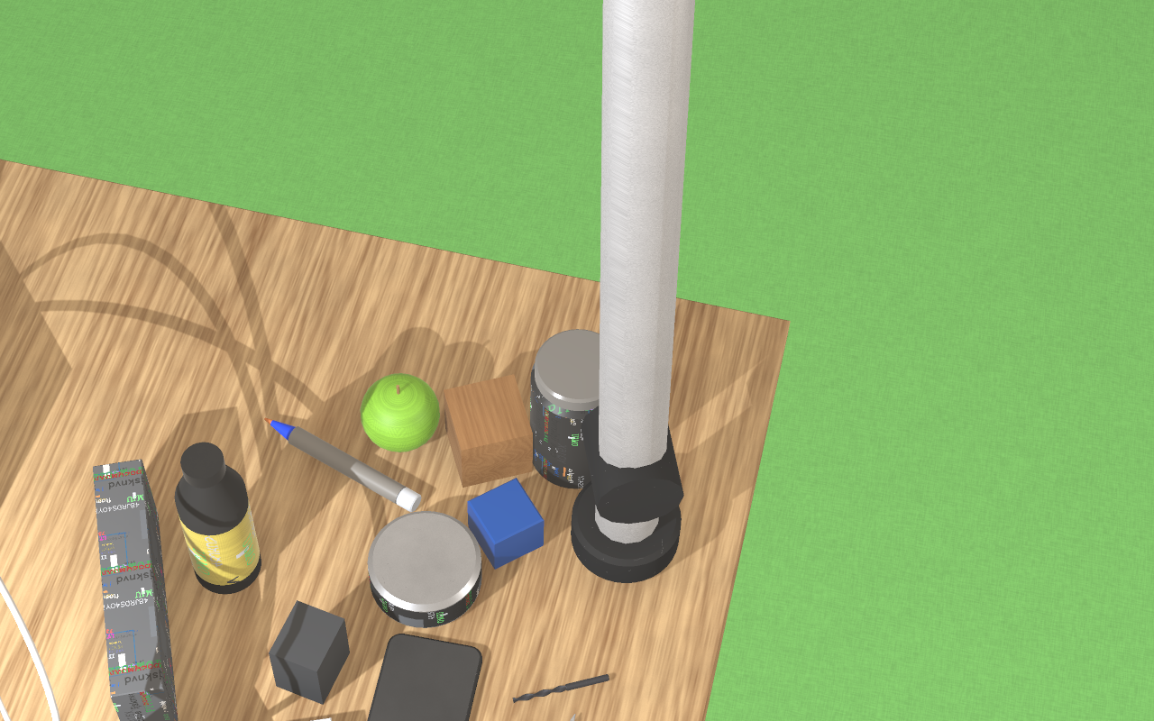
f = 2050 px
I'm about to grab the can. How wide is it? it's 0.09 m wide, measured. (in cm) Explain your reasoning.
Physical span ~ 9.0 cm (as stated)
No estimate is needed, so the answer is 9.0 cm.
